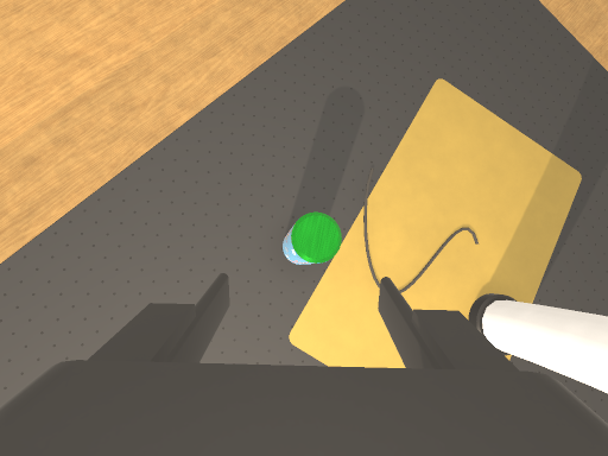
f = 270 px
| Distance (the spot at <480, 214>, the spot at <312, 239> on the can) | 34 centimeters |
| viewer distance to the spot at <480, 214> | 46 centimeters |
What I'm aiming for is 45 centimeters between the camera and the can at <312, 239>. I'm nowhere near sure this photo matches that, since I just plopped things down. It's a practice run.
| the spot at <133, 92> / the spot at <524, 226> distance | 128 centimeters |
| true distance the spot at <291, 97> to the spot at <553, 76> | 51 centimeters |
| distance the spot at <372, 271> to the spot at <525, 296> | 27 centimeters |
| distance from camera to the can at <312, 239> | 28 centimeters |
